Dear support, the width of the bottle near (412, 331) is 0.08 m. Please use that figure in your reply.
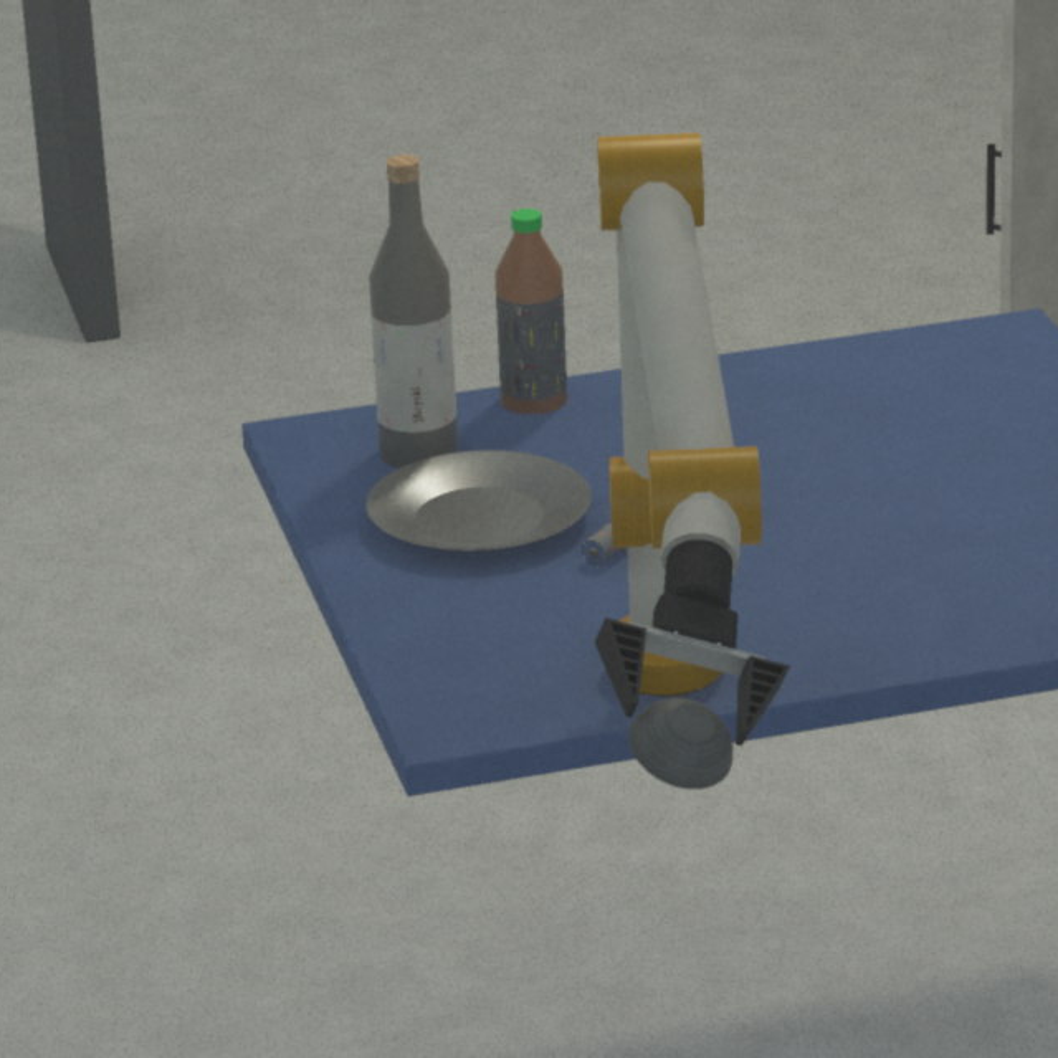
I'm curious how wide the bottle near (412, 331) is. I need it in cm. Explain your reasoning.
Actual size ~ 8.0 cm (from the question)
There's nothing to calculate: the width is 8.0 cm.
